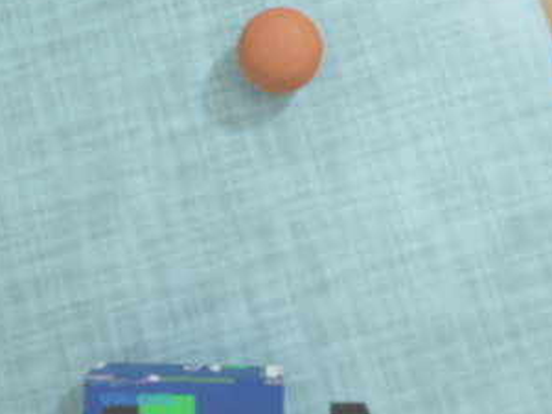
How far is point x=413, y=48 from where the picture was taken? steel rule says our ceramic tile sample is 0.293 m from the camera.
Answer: roughly 0.337 m
